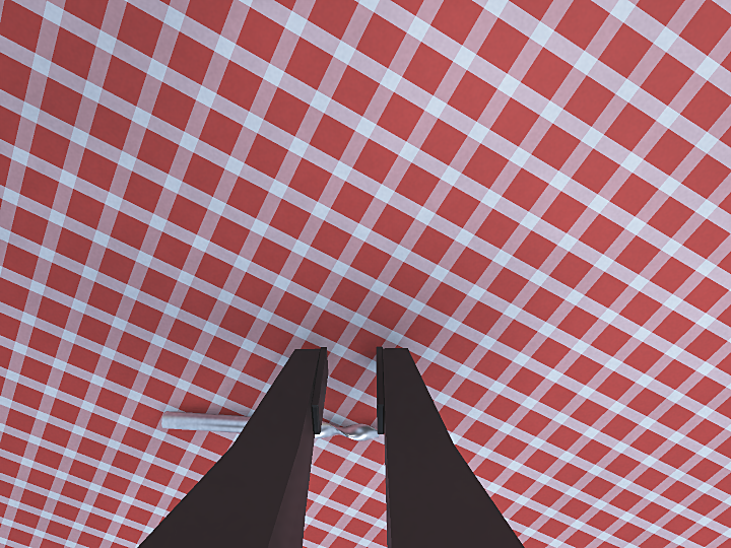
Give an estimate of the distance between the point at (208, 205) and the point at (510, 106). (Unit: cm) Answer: 6.5 centimeters.
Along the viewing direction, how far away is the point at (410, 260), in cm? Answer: 11.1 centimeters.
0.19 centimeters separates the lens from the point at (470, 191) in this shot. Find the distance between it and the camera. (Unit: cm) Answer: I think there's been a mix-up: it looks like 10.4 centimeters, not 0.19 centimeters.
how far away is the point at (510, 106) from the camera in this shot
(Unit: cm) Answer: 9.6 centimeters.
